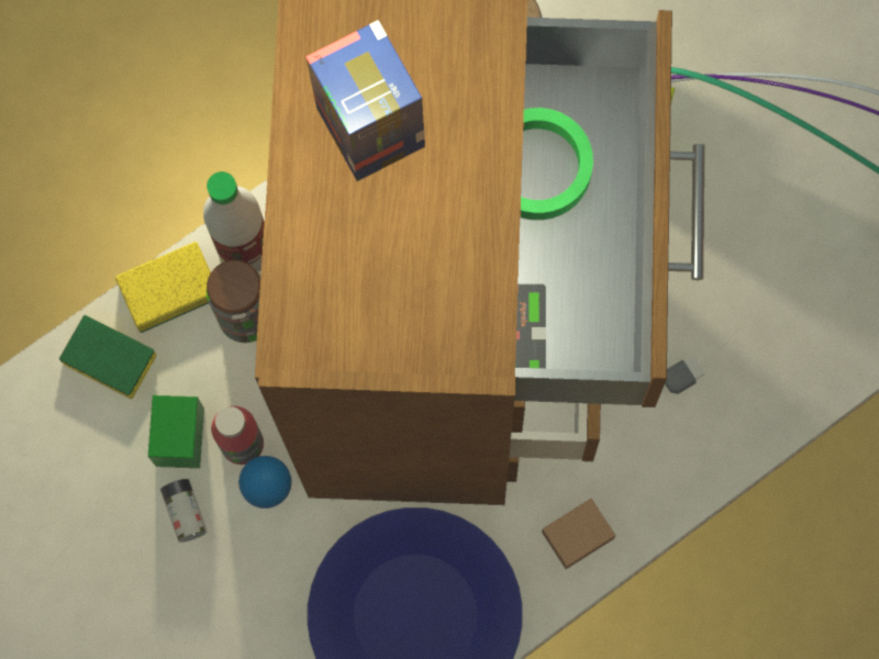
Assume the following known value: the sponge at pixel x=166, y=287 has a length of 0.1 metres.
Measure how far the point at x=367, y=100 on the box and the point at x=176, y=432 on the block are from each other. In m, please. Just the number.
0.69
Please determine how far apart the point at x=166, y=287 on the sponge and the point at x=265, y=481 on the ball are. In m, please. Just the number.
0.26
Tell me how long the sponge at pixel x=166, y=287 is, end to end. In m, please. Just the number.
0.1
